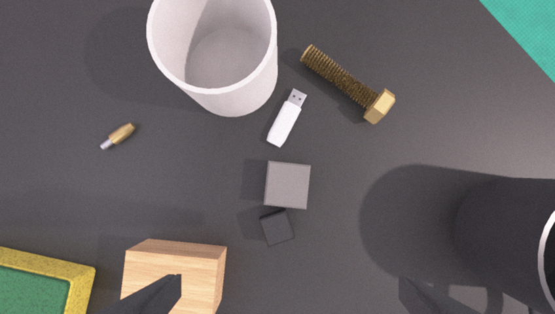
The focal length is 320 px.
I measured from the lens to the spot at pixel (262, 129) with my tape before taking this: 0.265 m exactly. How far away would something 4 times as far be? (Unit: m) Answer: 1.06
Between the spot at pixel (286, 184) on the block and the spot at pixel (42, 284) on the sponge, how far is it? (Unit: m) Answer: 0.184
